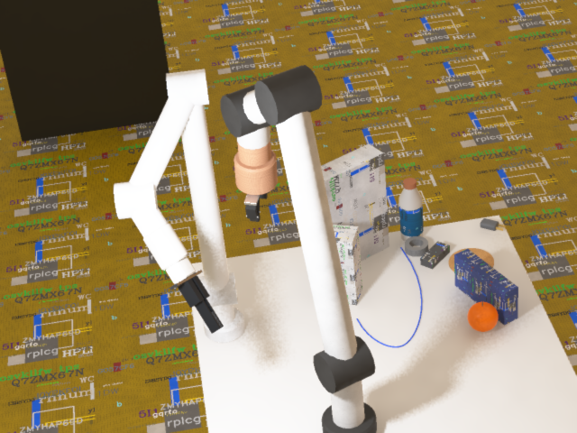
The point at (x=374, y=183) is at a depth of 300 centimetres.
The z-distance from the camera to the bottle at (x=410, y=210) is 308 centimetres.
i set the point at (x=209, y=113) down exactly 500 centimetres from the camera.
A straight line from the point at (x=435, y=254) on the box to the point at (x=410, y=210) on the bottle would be 12 centimetres long.
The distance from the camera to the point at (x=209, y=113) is 500 centimetres.
